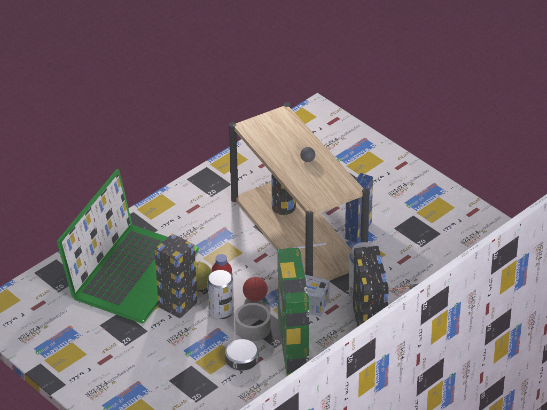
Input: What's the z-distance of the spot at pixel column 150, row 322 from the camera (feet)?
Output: 17.5 ft
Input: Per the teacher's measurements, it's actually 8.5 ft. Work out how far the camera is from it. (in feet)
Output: 8.5 ft
